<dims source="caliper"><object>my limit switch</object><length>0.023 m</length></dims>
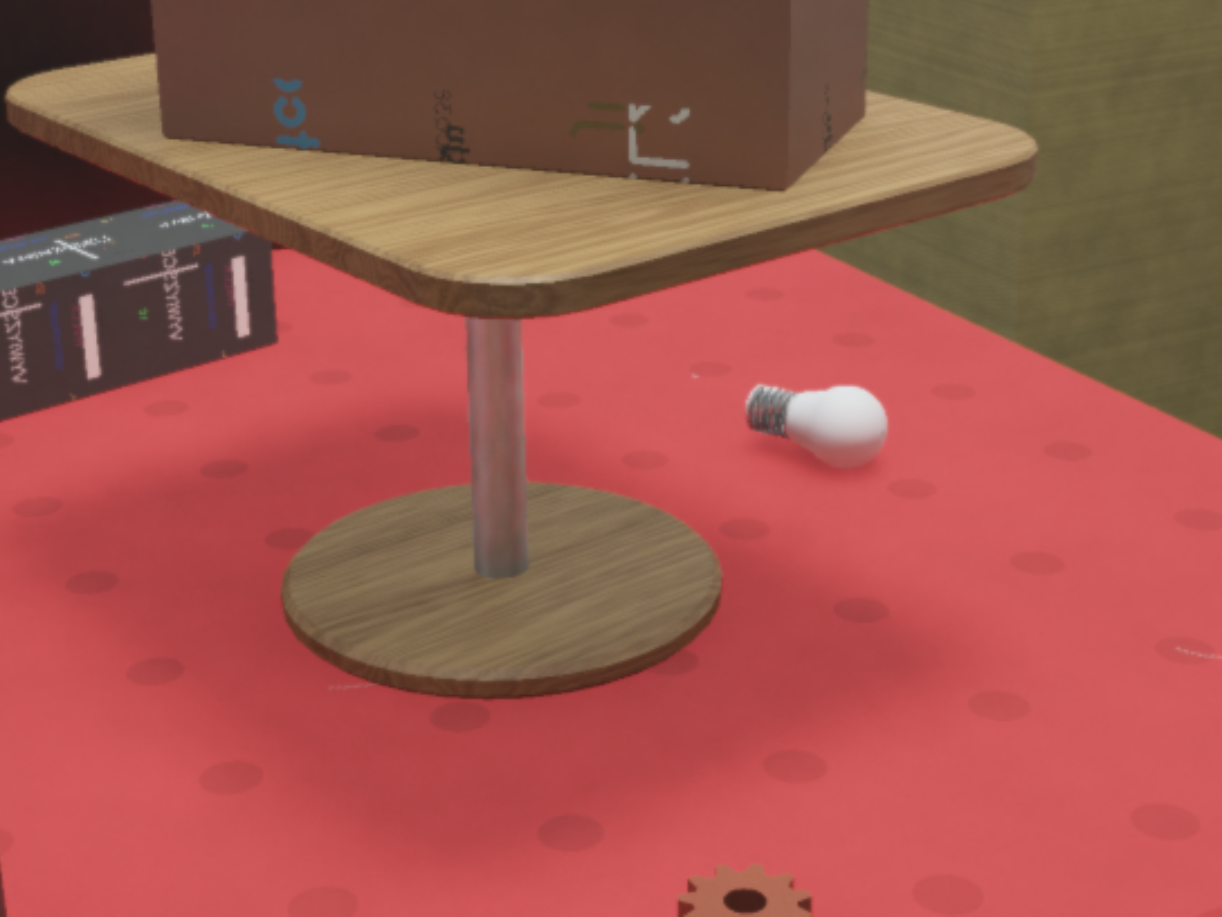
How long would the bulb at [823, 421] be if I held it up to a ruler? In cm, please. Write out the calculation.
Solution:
Distance ≈ 61.5 cm
Endpoints: (746, 424), (885, 427)
Size in pixels = √((885 − 746)² + (427 − 424)²) = 139 px
Focal length ≈ 2180 px
True size = distance × size in pixels / focal length = 61.5 × 139 / 2180 = 3.9 cm
